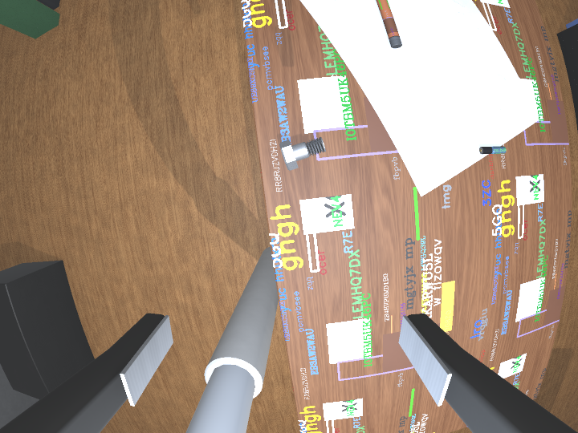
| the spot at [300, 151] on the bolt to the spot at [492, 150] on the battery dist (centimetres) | 27 |
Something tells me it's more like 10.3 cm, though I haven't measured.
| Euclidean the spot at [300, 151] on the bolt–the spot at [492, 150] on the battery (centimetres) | 27 |
